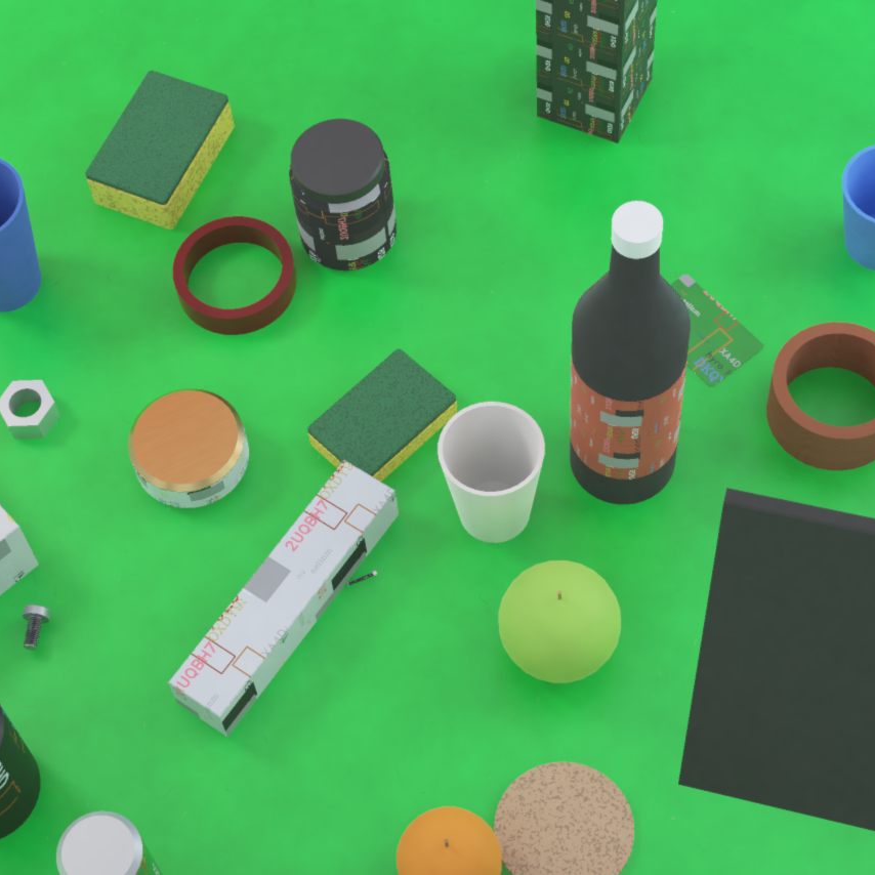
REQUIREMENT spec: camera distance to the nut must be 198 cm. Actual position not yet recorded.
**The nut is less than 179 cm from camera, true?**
Yes.

